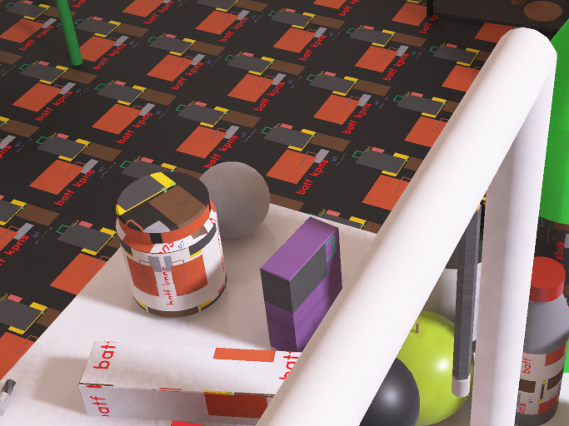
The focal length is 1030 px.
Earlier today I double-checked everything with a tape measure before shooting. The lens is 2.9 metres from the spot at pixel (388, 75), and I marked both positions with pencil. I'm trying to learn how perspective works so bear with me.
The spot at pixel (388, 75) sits 2.9 metres from the camera.
